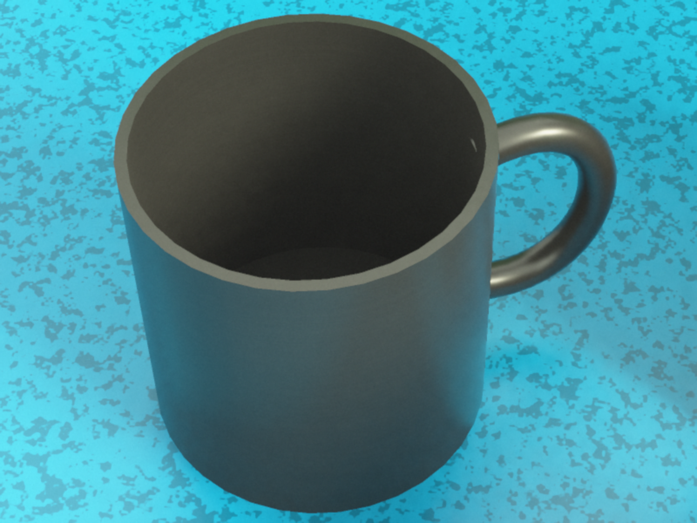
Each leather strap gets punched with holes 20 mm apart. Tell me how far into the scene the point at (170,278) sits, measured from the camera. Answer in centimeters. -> 37.6
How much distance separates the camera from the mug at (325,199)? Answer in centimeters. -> 46.7
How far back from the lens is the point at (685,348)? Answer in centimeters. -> 46.1
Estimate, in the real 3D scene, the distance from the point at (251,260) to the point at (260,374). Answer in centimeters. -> 9.7
